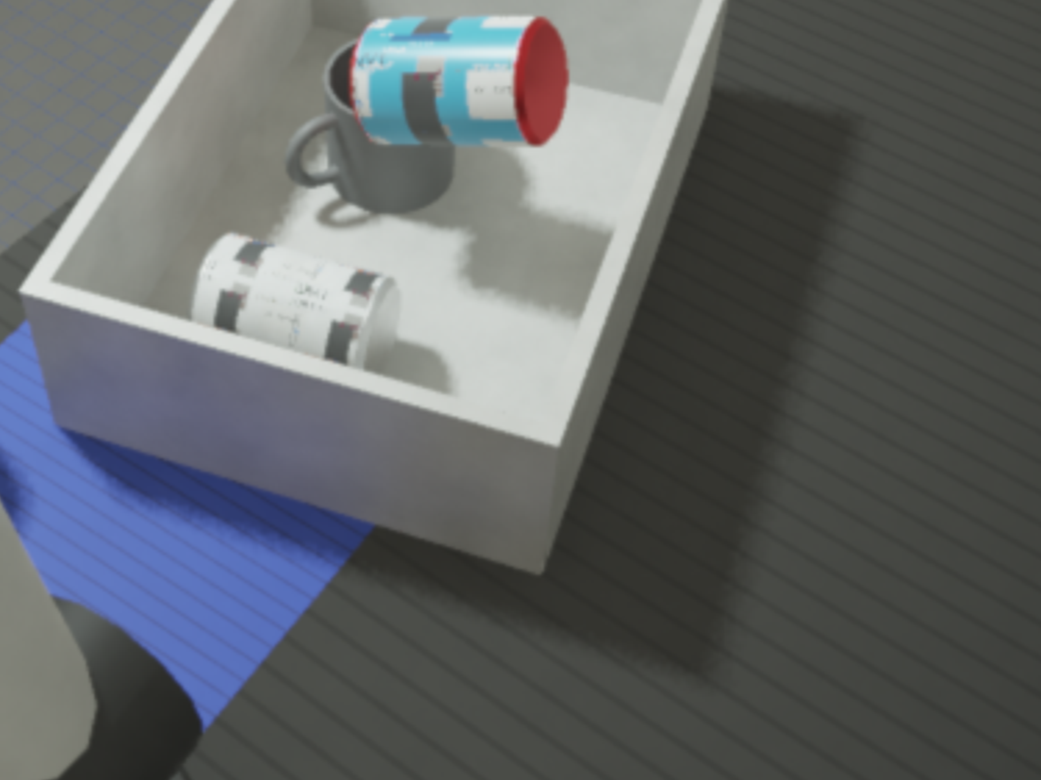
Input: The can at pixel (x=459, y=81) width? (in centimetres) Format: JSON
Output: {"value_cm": 7.2}
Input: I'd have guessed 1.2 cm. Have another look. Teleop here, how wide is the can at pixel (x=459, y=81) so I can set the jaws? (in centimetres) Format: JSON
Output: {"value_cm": 7.2}
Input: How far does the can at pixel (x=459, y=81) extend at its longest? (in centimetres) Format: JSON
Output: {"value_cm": 12.5}
